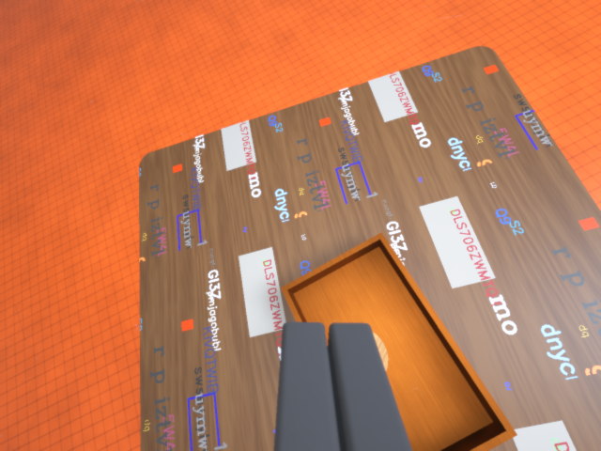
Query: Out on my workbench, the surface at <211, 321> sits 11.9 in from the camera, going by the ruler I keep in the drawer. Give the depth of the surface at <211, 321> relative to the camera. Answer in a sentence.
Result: That's given as 11.9 in.
